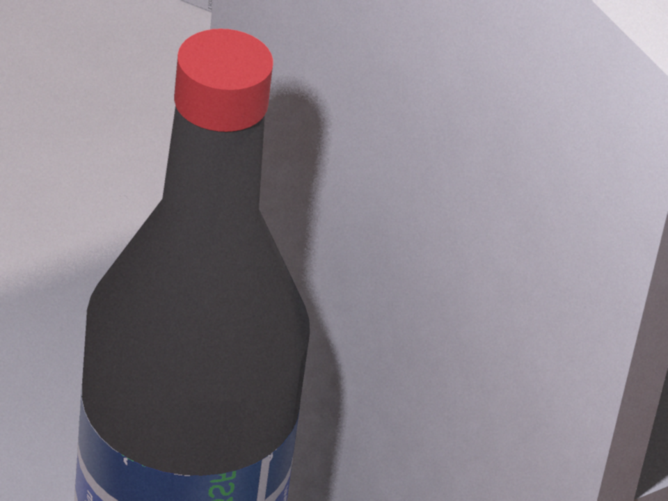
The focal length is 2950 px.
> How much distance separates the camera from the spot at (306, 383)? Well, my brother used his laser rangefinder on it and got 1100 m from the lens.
Roughly 1100 mm. The 1100 m figure must have the wrong number or unit.
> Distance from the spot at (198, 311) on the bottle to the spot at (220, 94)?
Approximately 84 mm.
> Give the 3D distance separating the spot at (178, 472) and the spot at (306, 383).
Just about 115 mm.
